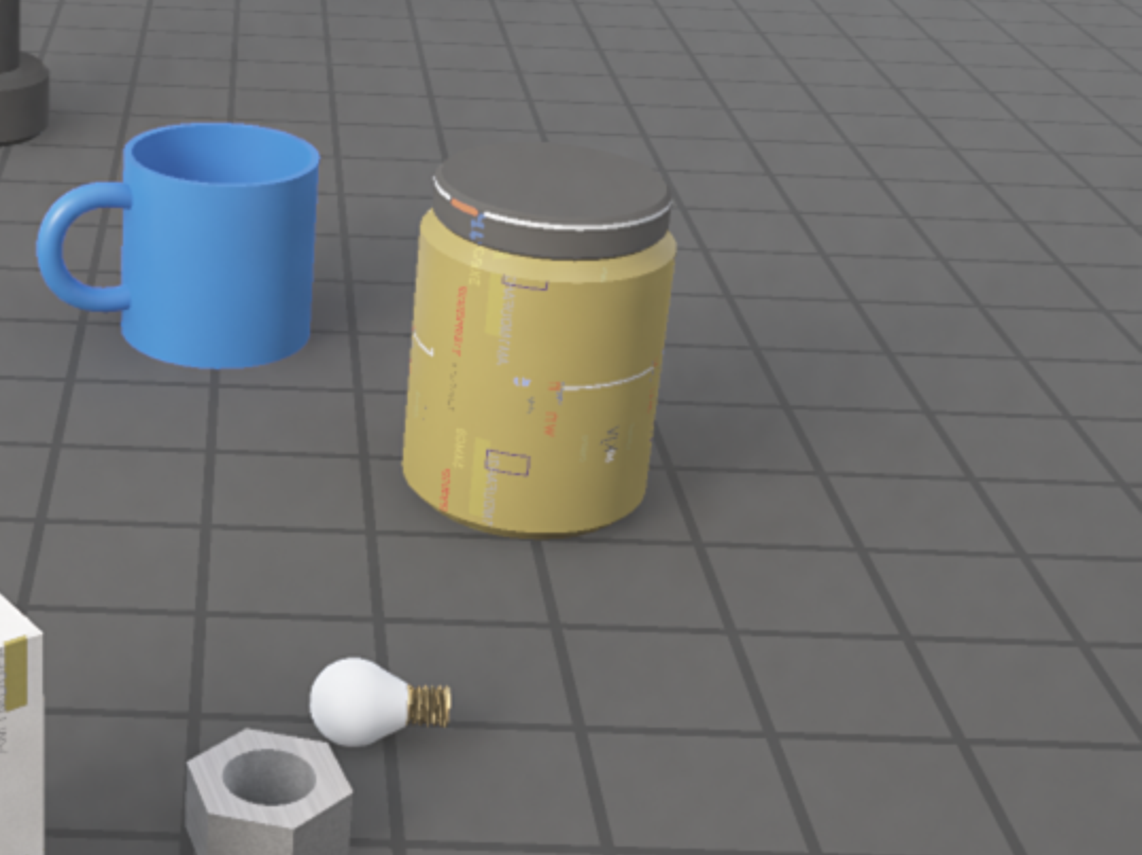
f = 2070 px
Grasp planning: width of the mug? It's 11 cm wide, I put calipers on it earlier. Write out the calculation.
Real size ≈ 11.0 cm (as stated)
So the width is 11.0 cm.
